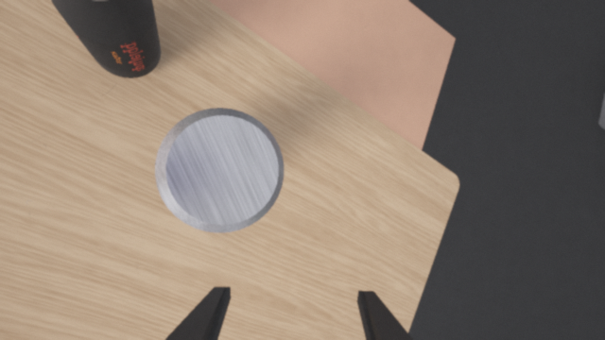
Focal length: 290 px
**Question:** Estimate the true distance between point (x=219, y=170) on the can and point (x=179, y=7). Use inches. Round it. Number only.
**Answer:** 8

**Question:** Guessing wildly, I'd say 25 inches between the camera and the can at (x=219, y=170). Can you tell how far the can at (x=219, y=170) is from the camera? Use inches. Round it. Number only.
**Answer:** 5

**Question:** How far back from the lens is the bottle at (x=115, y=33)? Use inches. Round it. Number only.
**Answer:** 6

